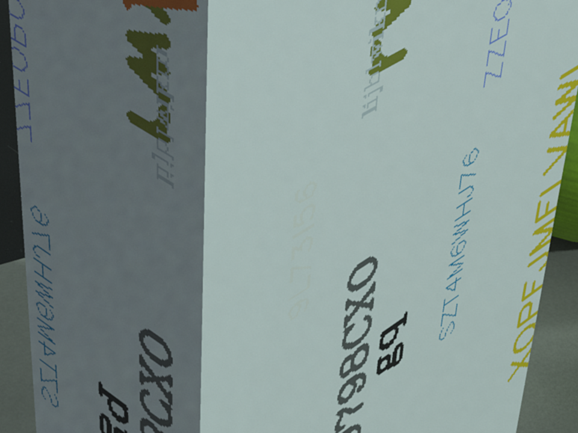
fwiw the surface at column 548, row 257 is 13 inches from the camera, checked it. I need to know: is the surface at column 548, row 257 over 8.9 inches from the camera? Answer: Yes.
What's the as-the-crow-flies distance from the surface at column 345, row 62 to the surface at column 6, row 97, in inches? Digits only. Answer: 45.7
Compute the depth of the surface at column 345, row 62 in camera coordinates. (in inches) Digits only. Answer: 7.3
